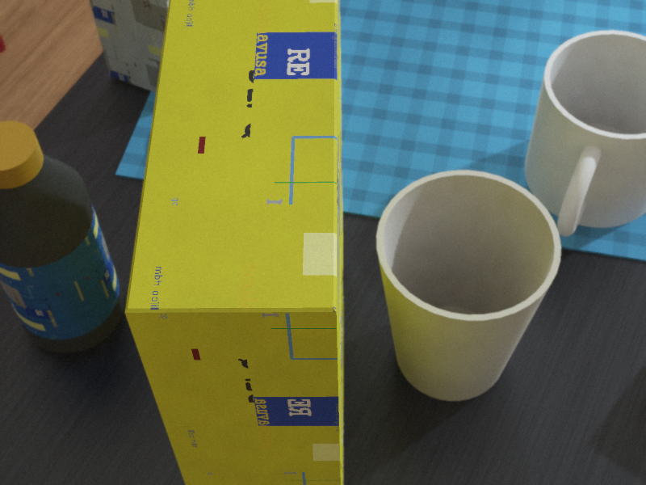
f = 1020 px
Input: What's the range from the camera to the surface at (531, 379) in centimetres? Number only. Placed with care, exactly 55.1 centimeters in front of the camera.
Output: 55.1
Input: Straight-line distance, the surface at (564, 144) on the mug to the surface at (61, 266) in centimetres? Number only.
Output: 27.8
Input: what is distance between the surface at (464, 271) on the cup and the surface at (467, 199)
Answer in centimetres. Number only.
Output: 5.5
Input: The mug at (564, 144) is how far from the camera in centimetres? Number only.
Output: 56.4
